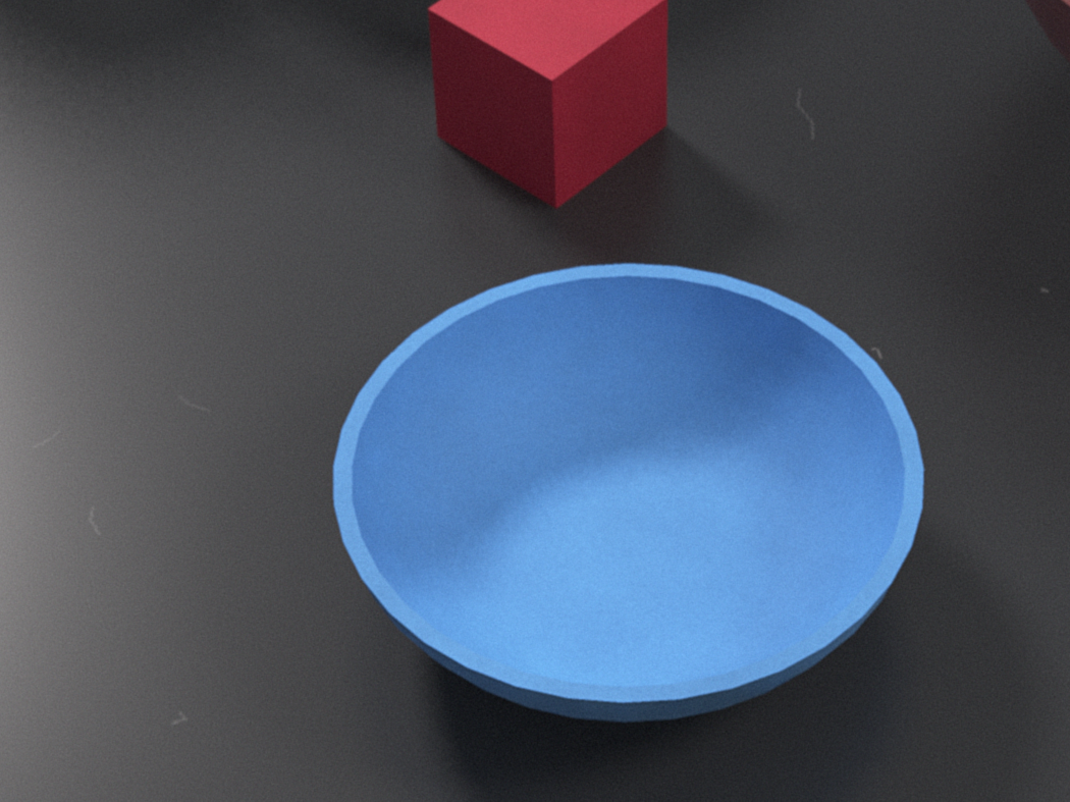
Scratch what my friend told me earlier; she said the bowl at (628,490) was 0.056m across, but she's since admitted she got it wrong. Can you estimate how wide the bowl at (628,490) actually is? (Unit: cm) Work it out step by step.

Depth ≈ 46.5 cm
Edge pixels: (334, 492), (921, 492)
Size in the image = 921 - 334 = 587 px
Focal length ≈ 2870 px
Physical size = depth * size in the image / focal length = 46.5 * 587 / 2870 = 9.5 cm
